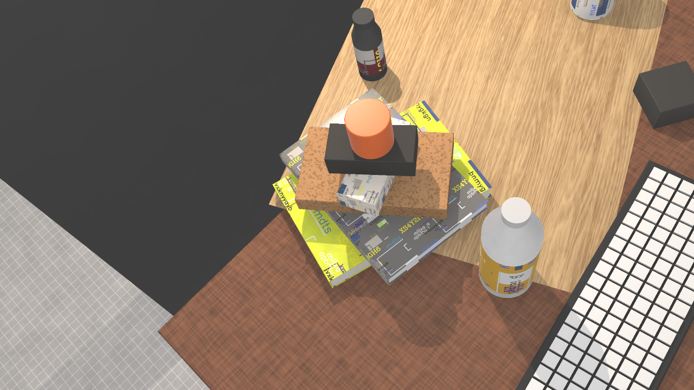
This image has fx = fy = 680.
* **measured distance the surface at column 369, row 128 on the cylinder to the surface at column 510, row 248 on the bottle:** 8 inches
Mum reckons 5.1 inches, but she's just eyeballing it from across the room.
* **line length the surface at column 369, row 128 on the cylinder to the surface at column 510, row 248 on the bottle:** 8 inches
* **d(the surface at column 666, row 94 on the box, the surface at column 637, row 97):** 2 inches
